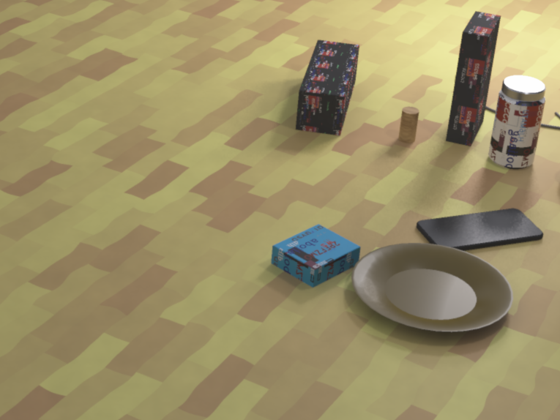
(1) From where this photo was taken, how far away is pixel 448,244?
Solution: Roughly 172 centimetres
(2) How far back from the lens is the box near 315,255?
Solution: Roughly 163 centimetres
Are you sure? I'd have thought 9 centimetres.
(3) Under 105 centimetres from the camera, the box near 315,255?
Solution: No
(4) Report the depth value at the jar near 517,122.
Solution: Roughly 189 centimetres
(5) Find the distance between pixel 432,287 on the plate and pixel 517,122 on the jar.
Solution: Roughly 37 centimetres
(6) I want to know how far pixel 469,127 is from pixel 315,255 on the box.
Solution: Roughly 46 centimetres
